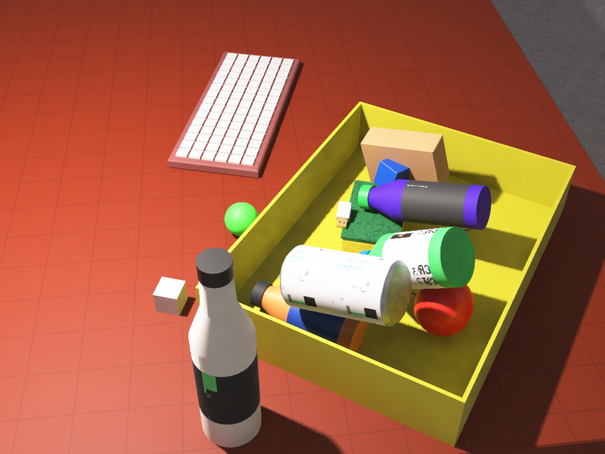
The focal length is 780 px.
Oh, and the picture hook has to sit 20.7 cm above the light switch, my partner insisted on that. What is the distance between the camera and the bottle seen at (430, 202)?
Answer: 89.5 cm, roughly.
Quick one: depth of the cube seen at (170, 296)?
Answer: It's 87.5 cm away.
